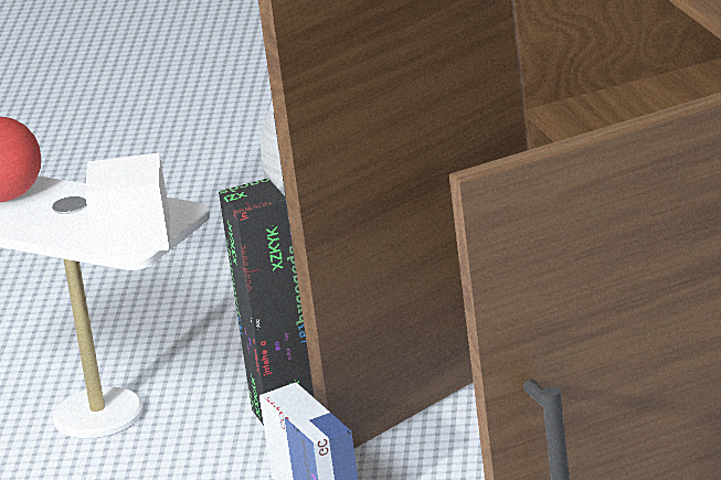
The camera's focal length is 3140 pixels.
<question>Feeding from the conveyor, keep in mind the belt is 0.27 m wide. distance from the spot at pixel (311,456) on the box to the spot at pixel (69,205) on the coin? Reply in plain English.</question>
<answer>Going straight from the spot at pixel (311,456) on the box to the spot at pixel (69,205) on the coin covers 0.28 m.</answer>
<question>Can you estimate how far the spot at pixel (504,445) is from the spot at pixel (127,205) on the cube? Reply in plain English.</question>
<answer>A string stretched from the spot at pixel (127,205) on the cube to the spot at pixel (504,445) would measure 0.46 m.</answer>
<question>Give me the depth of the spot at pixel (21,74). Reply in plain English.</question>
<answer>The depth of the spot at pixel (21,74) is 2.97 m.</answer>
